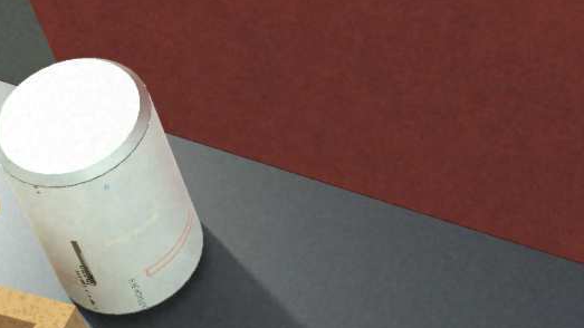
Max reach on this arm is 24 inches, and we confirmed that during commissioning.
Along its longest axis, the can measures 4.9 inches.
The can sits 33.1 inches from the camera.
